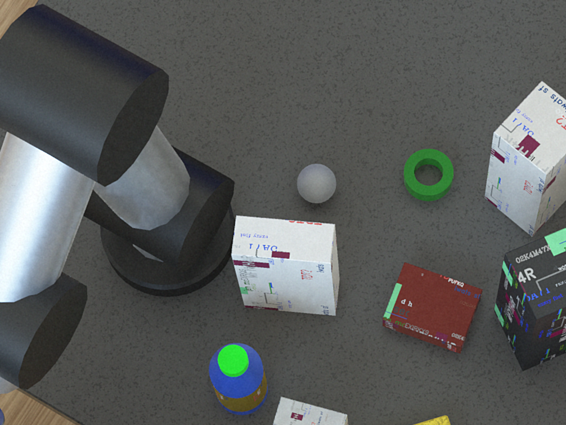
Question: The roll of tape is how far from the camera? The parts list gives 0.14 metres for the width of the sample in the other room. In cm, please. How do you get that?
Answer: Actual span: about 5.3 cm
Edges: (404, 174), (453, 174)
Span in pixels = 453 - 404 = 49 px
Focal length: about 1910 px
Distance from the camera = focal length * actual span / span in pixels = 1910 * 5.3 / 49 = 206.6 cm
